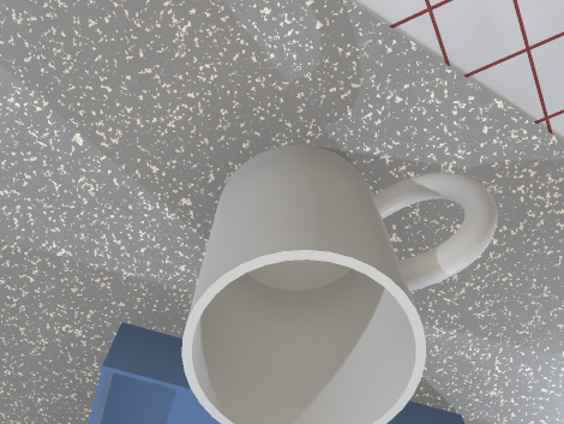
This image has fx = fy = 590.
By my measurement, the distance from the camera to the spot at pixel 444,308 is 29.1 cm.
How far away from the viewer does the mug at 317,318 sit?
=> 25.8 cm from the camera.
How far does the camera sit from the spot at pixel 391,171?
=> 26.3 cm.
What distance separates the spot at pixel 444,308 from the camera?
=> The stated value is 29.1 cm.
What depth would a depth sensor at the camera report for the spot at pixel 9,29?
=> The depth is 24 cm.
